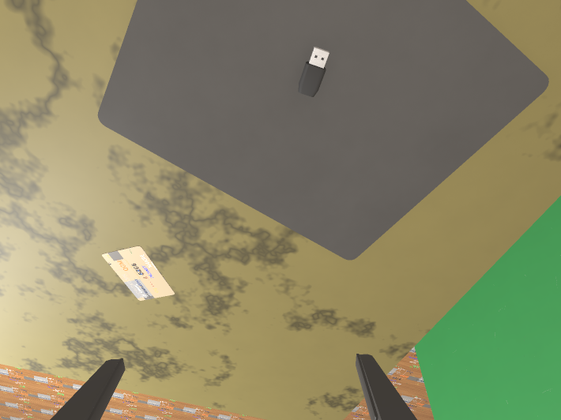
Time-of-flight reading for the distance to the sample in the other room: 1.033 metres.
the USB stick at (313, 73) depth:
0.272 metres
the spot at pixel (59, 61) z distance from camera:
0.289 metres
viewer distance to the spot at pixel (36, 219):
0.391 metres
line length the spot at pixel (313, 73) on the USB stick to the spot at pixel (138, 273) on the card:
0.314 metres
